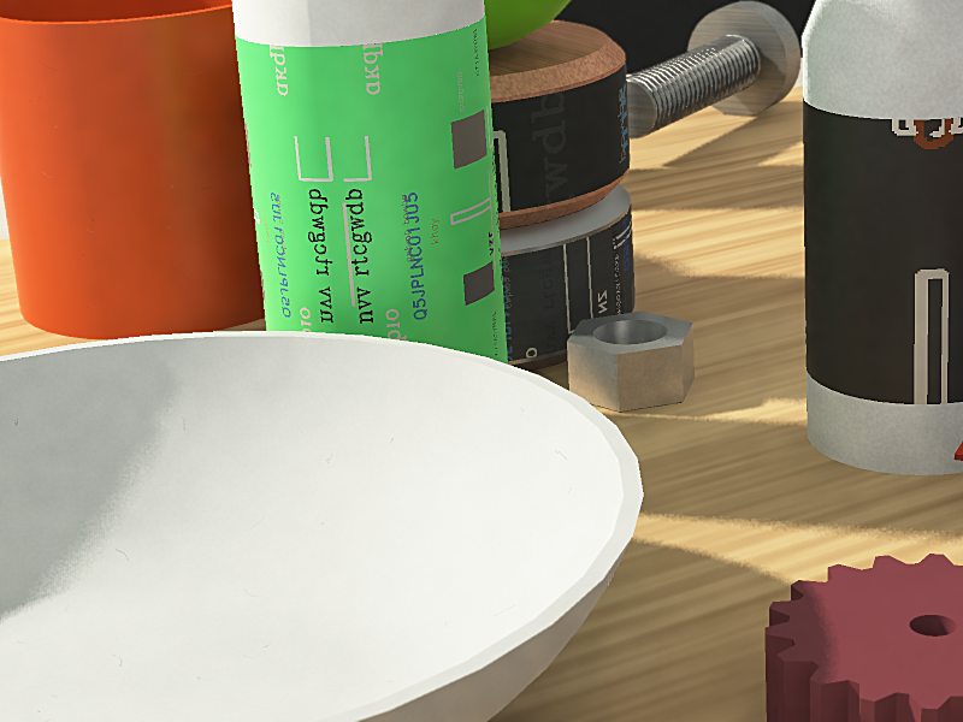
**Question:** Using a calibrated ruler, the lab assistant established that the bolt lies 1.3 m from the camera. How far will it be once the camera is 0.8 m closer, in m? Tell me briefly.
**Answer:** It works out to 0.5 m.

